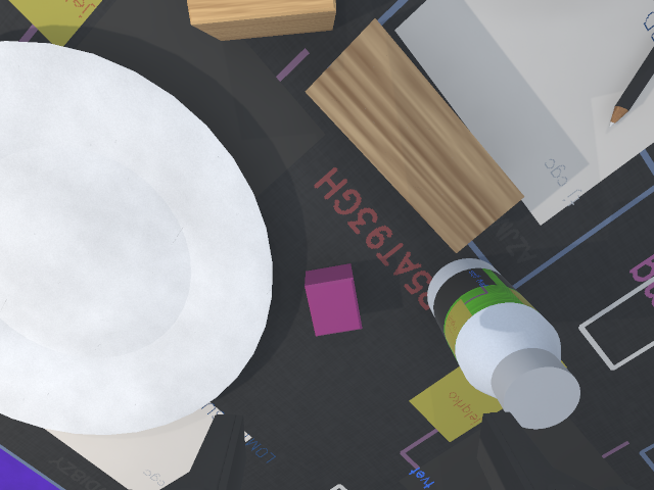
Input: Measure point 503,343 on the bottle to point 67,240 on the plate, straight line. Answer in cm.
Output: Around 23.4 cm.
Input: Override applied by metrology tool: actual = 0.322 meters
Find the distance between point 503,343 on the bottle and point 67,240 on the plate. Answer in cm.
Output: 32.2 cm.
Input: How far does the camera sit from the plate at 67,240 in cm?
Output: Around 33.1 cm.
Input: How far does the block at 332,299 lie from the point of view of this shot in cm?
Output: Around 32.4 cm.
